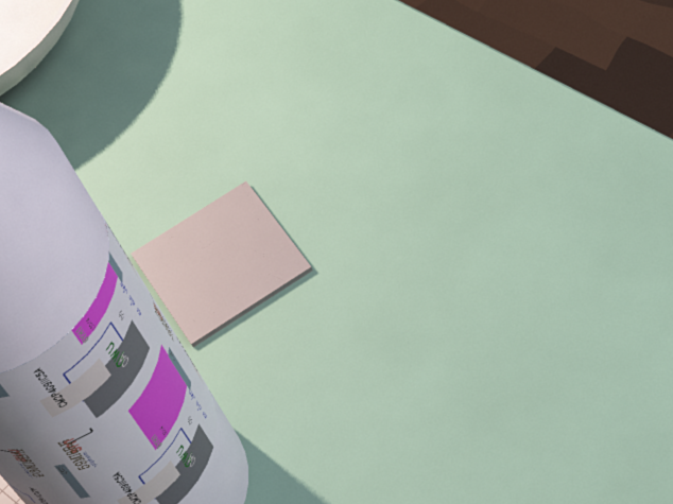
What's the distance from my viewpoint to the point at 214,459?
The distance from the camera to the point at 214,459 is 0.627 m.

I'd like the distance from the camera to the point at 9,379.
The camera sees the point at 9,379 at a depth of 0.53 m.

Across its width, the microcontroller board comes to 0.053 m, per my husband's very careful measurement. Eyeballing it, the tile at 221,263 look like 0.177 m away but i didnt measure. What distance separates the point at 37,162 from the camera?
The depth of the point at 37,162 is 0.507 m.

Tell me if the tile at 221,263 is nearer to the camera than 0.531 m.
no

